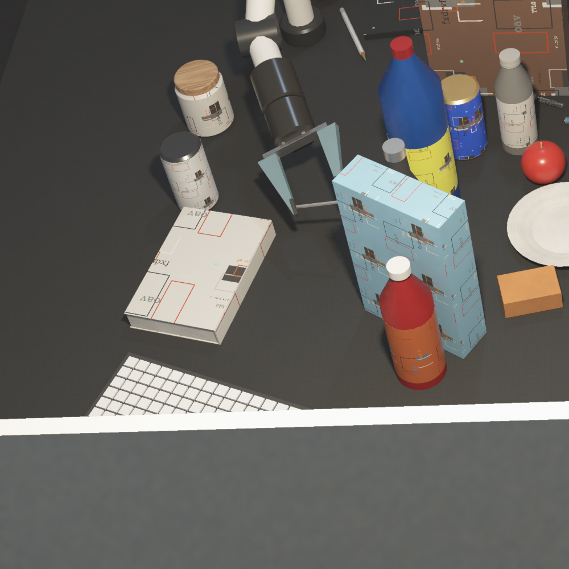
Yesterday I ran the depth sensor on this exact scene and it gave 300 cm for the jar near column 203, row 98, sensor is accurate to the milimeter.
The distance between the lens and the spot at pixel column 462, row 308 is 251 cm.
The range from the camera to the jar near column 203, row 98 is 300 cm.
